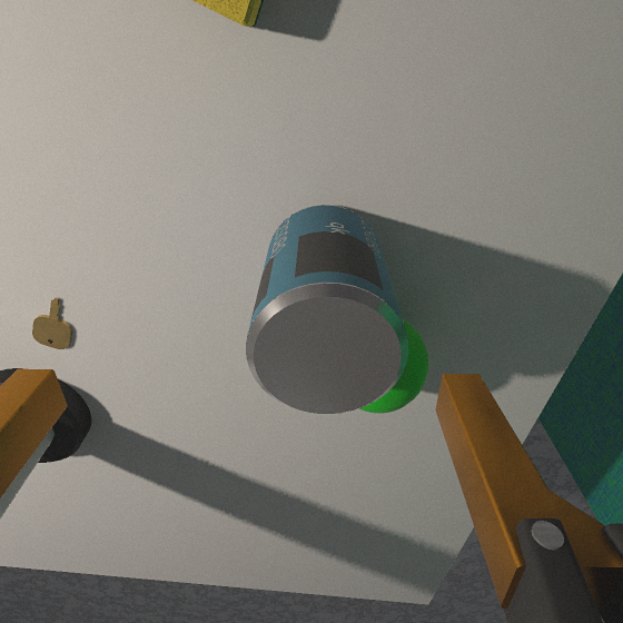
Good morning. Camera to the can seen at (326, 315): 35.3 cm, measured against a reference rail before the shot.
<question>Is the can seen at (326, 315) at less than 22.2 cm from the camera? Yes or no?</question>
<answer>No.</answer>
